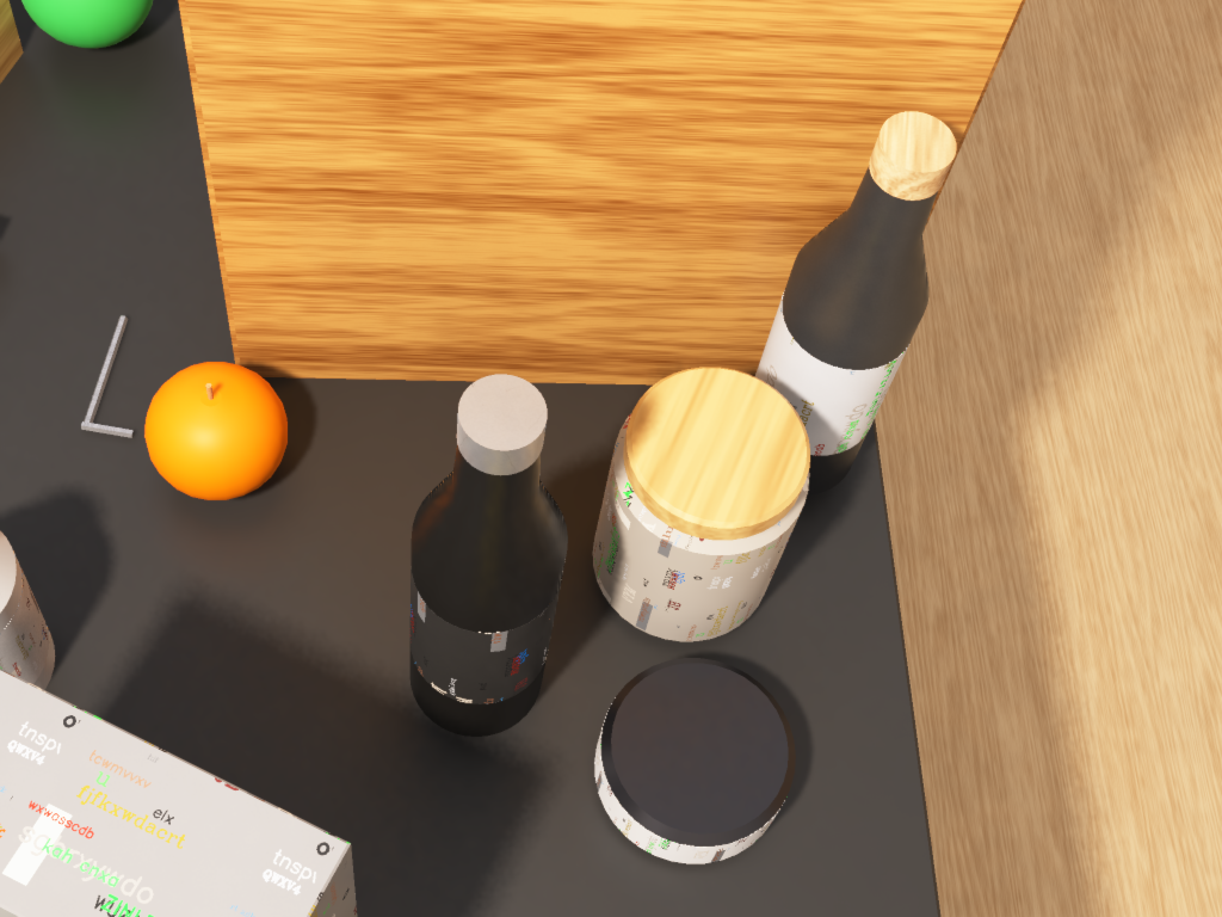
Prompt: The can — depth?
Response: 0.719 metres

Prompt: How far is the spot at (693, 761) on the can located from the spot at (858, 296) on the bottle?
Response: 0.208 metres

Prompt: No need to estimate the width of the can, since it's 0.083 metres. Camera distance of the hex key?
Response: 0.814 metres

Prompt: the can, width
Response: 0.083 metres

